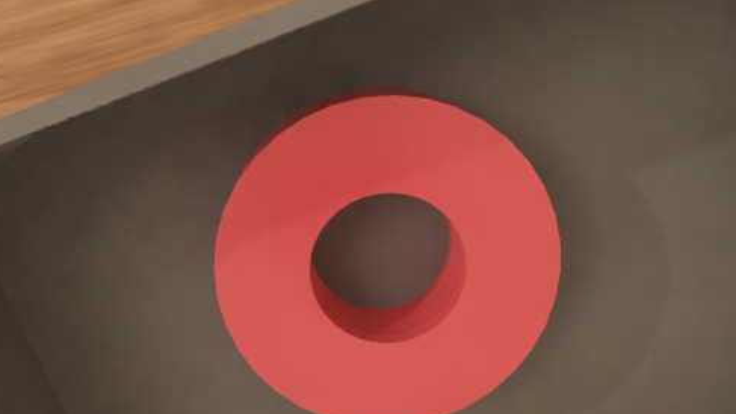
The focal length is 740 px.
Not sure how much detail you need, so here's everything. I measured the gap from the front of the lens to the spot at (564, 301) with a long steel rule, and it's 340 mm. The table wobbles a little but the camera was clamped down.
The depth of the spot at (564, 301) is 340 mm.
